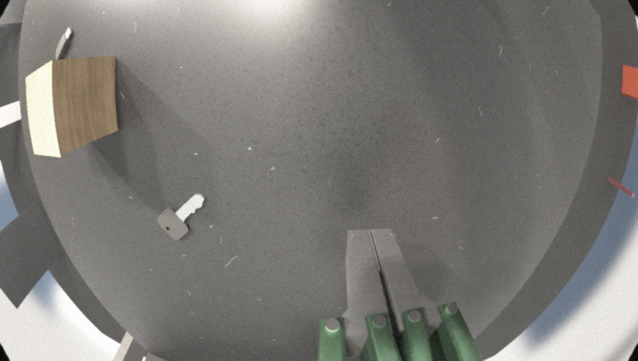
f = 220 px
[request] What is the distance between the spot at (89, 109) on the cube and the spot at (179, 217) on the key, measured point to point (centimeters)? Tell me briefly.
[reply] Close to 9.6 cm.
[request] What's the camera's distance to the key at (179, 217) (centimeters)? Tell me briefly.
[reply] Maybe 13.1 cm.
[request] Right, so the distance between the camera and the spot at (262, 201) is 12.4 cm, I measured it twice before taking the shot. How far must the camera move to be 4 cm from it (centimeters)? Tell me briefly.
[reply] That comes to 8.4 cm.
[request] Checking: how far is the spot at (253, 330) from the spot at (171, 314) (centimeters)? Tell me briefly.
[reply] Straight line: 10.7 cm.
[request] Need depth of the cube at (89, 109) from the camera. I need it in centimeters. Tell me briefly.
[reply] The camera is 7.2 cm from the cube at (89, 109).
